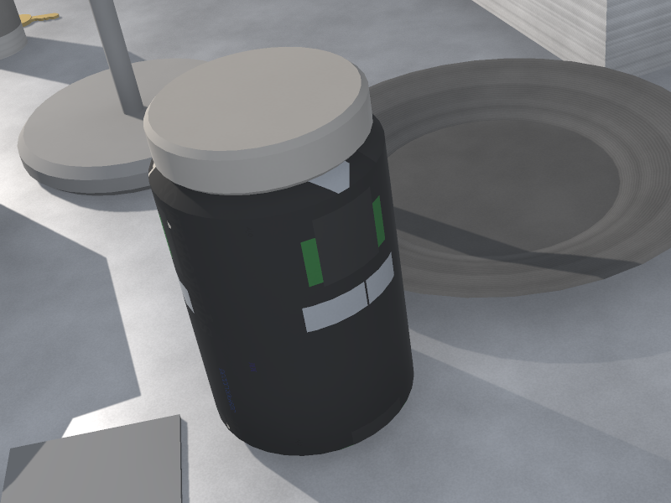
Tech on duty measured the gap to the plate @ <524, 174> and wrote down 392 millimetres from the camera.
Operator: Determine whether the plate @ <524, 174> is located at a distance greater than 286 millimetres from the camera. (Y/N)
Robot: Y
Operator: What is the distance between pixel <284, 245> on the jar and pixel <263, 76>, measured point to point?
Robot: approx. 49 millimetres
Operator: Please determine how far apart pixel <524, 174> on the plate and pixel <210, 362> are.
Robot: approx. 171 millimetres
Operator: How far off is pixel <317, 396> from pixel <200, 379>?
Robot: approx. 68 millimetres
